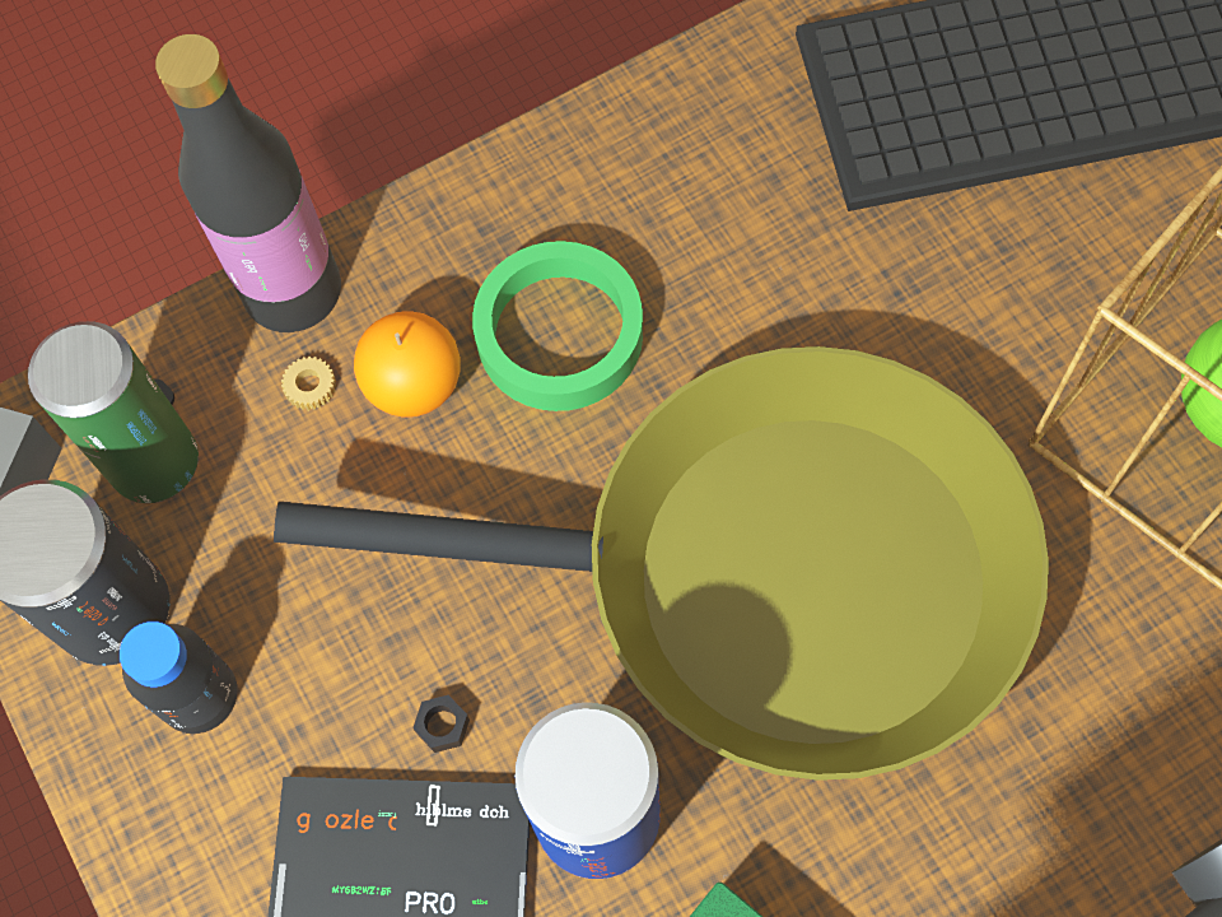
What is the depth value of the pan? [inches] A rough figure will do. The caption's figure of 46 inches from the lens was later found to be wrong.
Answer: 36 inches
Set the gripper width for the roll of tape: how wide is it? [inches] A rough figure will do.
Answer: 4 inches
